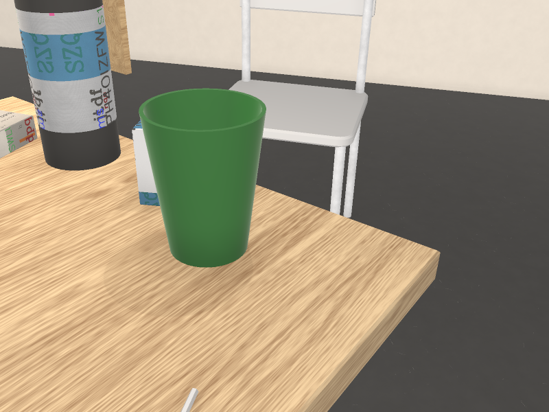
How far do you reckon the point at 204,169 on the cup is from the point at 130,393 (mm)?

144

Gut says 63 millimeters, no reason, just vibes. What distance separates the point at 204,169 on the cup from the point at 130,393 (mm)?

144

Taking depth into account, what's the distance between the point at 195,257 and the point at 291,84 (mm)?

1506

